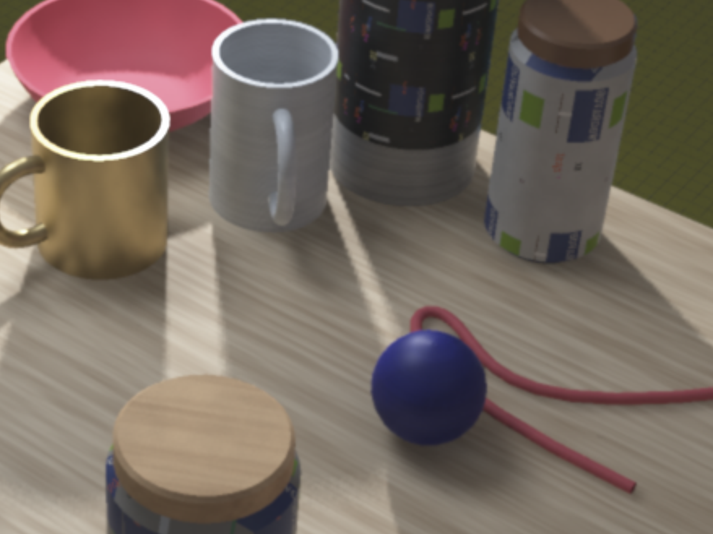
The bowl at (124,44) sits 46 in from the camera.
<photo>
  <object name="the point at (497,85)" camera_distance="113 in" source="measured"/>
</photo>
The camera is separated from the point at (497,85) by 113 in.
